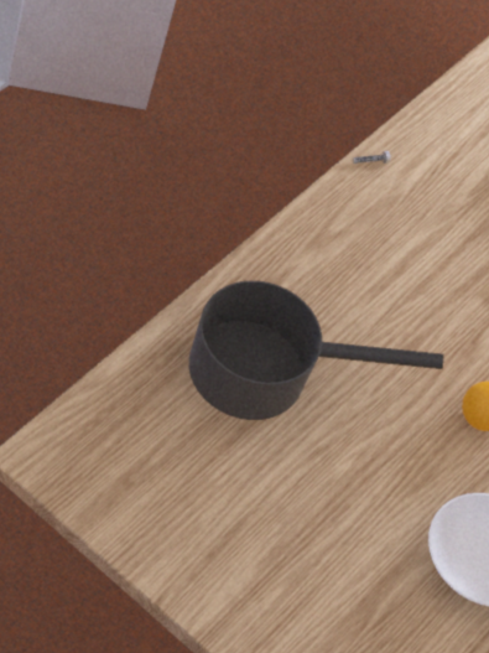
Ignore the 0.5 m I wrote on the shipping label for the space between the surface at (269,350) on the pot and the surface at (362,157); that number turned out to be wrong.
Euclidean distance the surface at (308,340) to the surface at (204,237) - 1.21 m
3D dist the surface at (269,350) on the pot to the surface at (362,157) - 0.39 m
